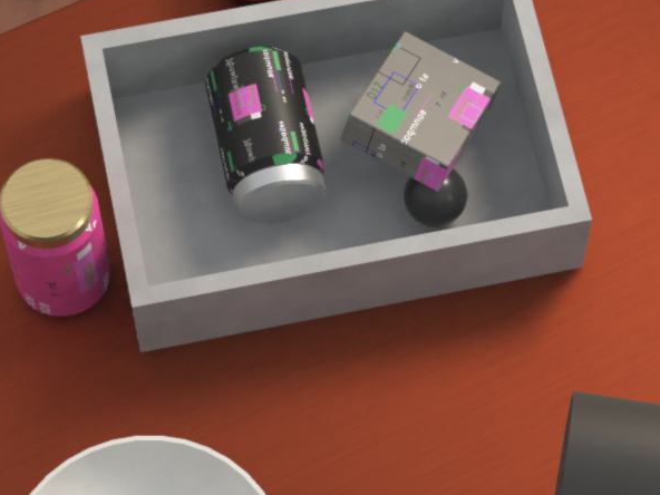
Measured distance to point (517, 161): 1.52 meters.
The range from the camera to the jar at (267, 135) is 1.47 meters.
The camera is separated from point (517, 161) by 1.52 meters.
